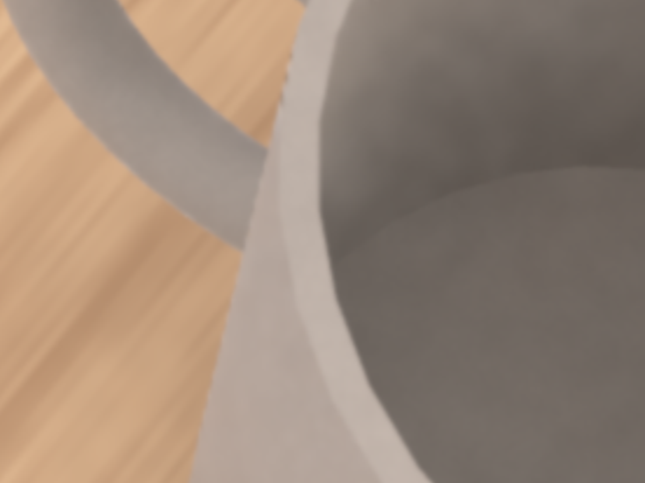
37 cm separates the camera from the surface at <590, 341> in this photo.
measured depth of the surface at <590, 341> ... 37 cm
